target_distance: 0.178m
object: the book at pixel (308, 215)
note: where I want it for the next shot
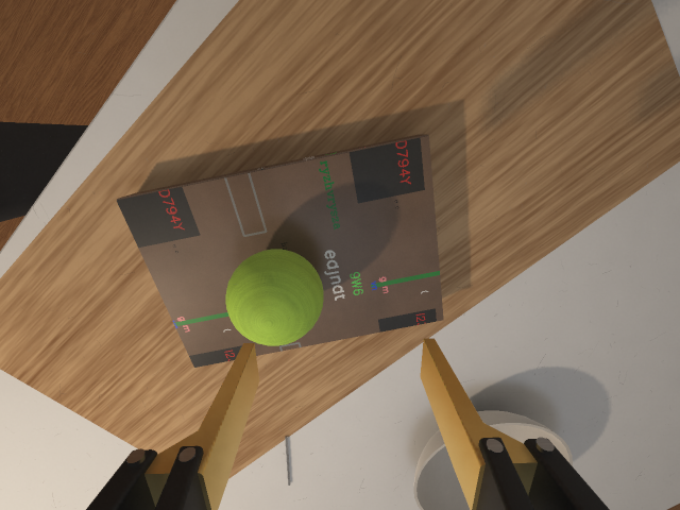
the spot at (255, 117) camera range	0.228m
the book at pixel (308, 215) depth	0.229m
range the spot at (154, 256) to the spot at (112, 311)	0.095m
